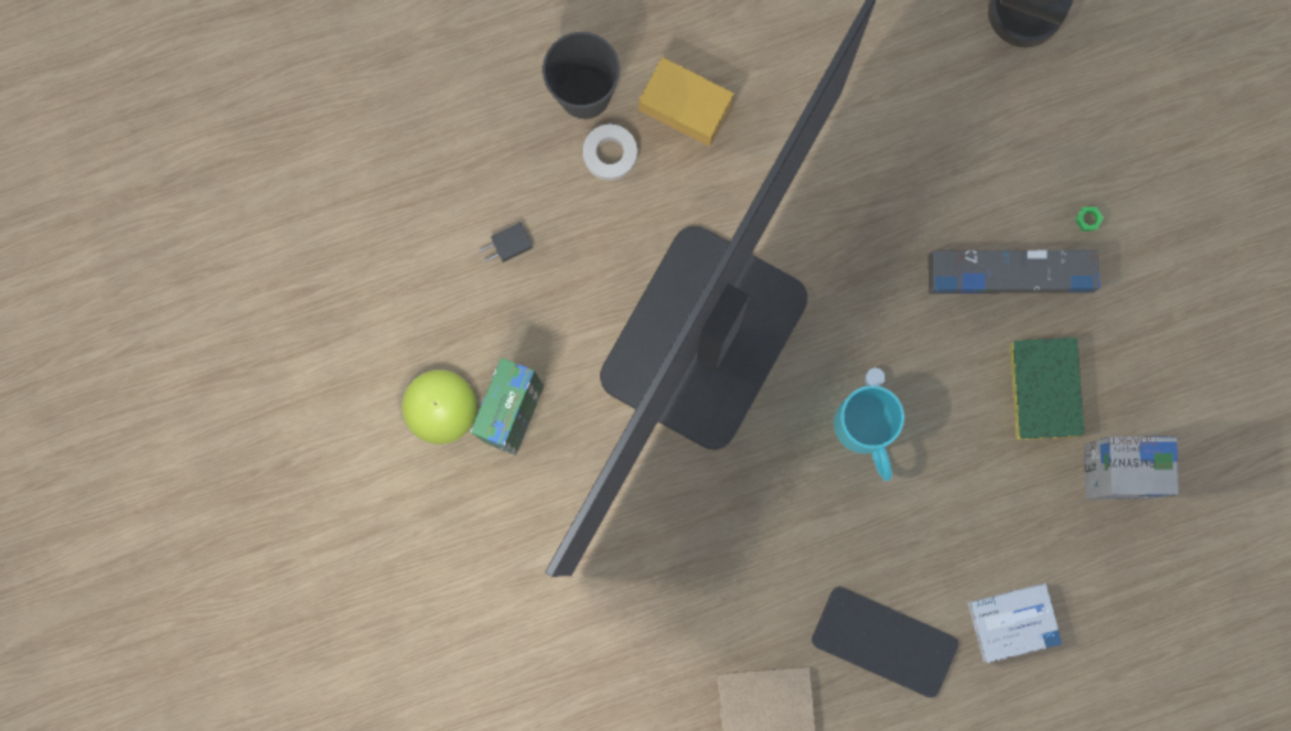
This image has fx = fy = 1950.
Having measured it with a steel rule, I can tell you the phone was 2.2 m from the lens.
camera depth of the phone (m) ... 2.2
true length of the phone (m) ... 0.15
